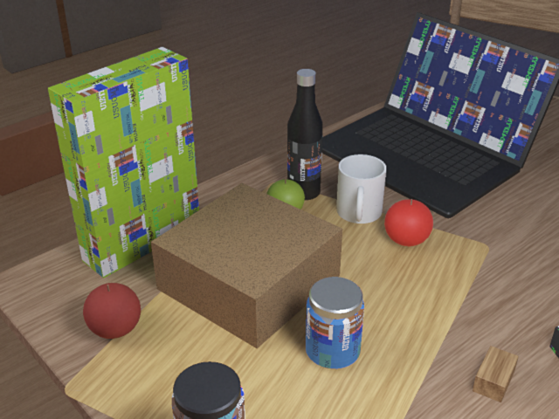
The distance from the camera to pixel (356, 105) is 127.2 inches.
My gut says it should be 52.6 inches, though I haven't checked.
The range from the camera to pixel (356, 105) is 127.2 inches.
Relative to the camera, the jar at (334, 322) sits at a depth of 36.9 inches.
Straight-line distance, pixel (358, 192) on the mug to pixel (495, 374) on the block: 14.9 inches.
